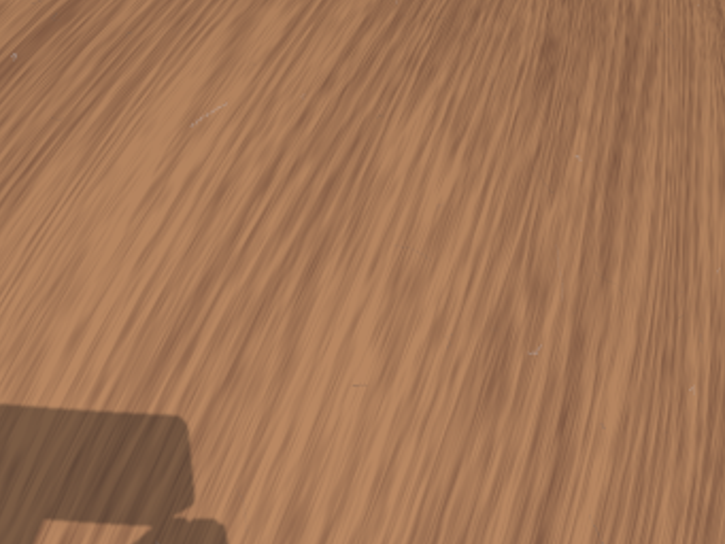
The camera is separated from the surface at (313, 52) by 24.5 cm.
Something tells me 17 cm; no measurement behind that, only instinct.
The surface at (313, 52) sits 24.5 cm from the camera.
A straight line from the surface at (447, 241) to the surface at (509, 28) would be 13.4 cm long.
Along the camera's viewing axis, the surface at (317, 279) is 20.3 cm out.
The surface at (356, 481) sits 17.9 cm from the camera.
